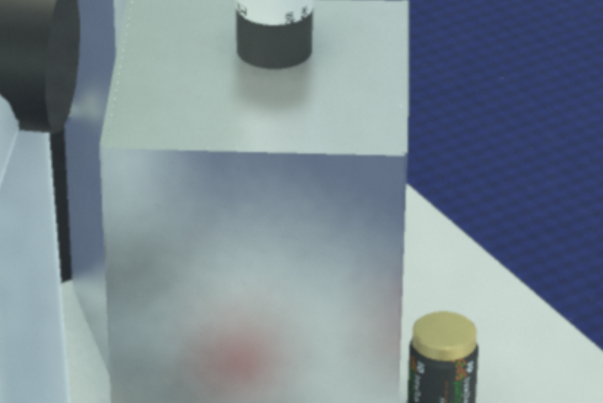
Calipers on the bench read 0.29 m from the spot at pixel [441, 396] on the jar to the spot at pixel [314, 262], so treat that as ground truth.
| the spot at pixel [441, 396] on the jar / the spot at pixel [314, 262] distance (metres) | 0.29 |
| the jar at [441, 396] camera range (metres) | 2.09 |
